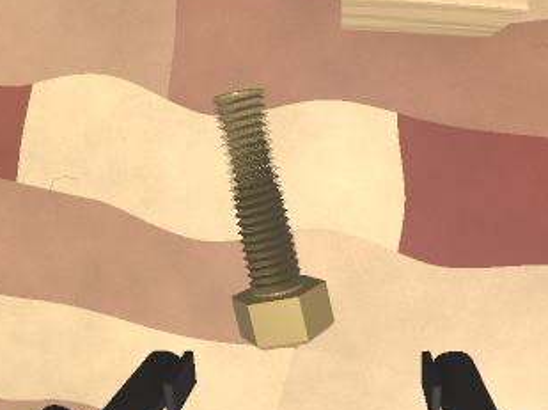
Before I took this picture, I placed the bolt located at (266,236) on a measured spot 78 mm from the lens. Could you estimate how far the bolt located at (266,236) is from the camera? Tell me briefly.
The depth is 78 mm.
